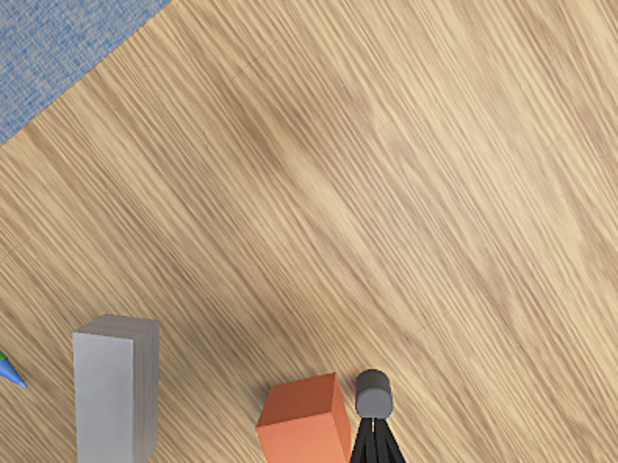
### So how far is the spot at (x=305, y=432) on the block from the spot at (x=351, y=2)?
25.8 centimeters

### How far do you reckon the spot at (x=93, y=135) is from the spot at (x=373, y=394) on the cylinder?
24.7 centimeters

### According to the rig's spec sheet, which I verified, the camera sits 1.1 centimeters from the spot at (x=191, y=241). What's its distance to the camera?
About 26.2 centimeters, going by the photo. Is 1.1 centimeters a typo?

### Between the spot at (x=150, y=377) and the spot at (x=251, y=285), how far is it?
9.8 centimeters

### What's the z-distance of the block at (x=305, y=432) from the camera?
22 centimeters

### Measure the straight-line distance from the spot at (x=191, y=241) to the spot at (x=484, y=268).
19.9 centimeters

